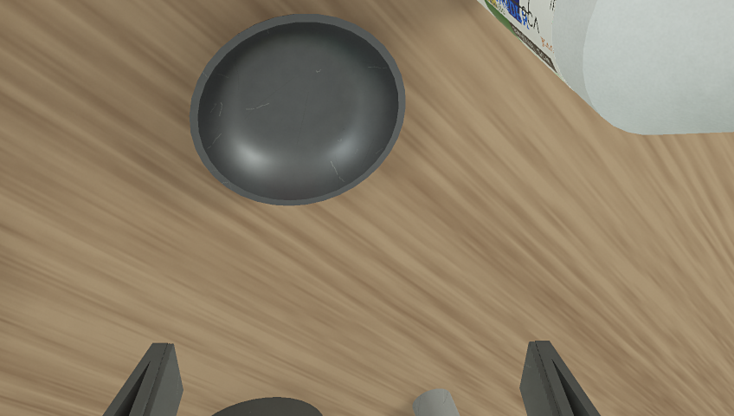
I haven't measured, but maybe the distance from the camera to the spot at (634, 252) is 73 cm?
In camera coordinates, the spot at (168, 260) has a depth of 30.2 cm.
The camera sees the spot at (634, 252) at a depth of 39.3 cm.
